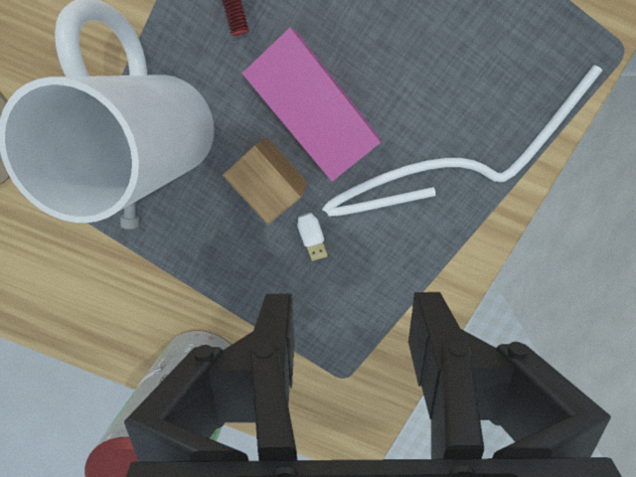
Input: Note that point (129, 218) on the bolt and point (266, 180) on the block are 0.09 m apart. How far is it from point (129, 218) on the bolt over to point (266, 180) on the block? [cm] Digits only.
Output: 9
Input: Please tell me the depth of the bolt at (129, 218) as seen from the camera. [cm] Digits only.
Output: 25.3
